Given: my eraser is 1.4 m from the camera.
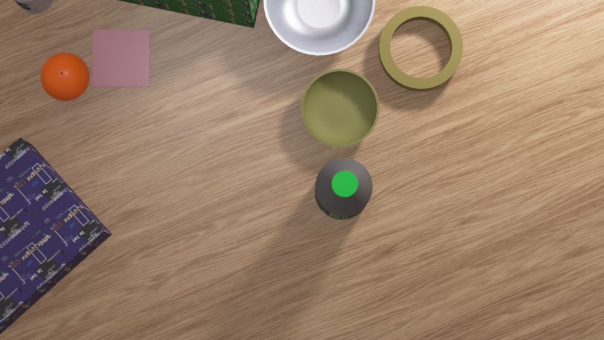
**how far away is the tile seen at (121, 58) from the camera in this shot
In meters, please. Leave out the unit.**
1.96

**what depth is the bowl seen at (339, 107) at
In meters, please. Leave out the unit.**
1.95

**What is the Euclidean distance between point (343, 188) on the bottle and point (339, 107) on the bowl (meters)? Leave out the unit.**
0.17

